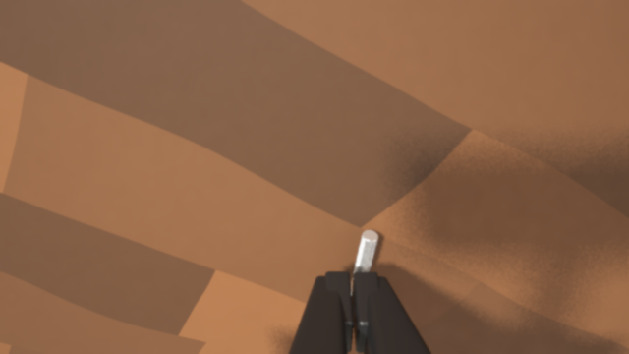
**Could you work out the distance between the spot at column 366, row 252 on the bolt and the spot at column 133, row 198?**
about 7.1 centimetres

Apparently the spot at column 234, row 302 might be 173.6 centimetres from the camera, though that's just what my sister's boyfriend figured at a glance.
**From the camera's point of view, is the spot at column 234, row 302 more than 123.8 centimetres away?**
nope

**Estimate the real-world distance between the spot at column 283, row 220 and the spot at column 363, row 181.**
about 2.8 centimetres

